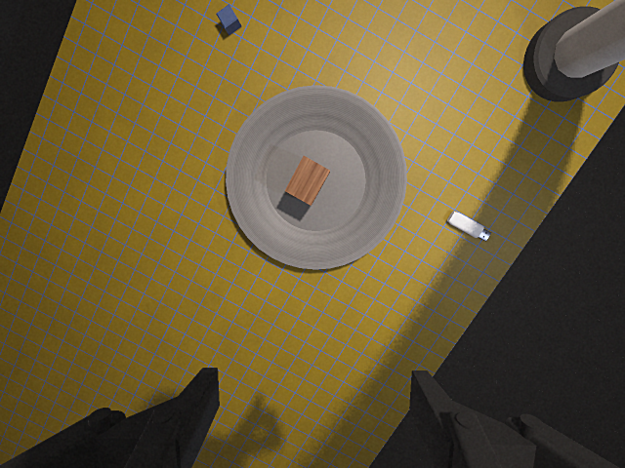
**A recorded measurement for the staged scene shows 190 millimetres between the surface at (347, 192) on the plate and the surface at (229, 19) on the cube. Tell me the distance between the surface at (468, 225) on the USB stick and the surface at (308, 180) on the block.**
166 millimetres

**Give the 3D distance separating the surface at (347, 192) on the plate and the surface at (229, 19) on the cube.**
190 millimetres

